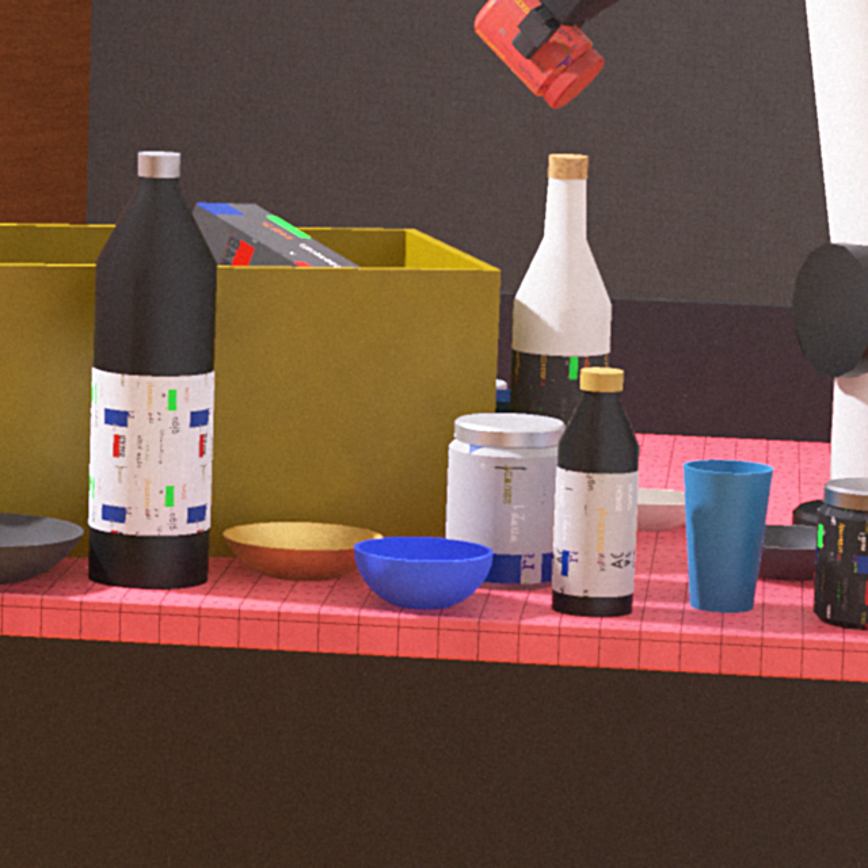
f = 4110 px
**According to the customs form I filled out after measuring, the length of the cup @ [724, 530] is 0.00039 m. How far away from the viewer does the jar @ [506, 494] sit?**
about 2.99 m

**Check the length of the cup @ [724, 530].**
That 0.00039 m doesn't fit this picture. I'd estimate 0.12 m.

